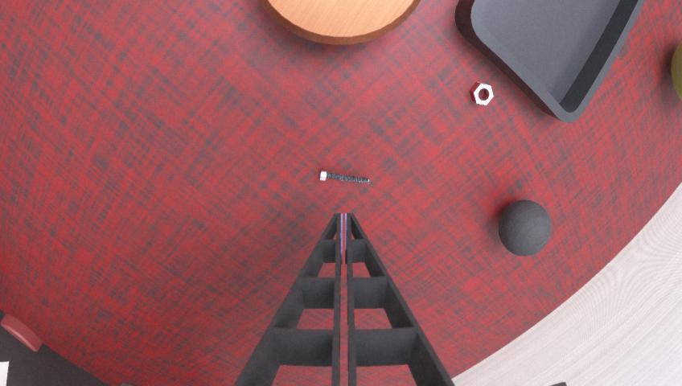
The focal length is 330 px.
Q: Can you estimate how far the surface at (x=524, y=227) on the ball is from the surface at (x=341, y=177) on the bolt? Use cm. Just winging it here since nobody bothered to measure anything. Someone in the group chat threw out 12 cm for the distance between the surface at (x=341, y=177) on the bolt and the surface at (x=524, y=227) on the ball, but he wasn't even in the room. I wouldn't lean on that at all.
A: 13.2 cm
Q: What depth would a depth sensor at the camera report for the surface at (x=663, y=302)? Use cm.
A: 32.2 cm
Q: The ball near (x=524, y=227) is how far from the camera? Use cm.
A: 20.3 cm
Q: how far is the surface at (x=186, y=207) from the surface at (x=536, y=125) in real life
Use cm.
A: 25.4 cm
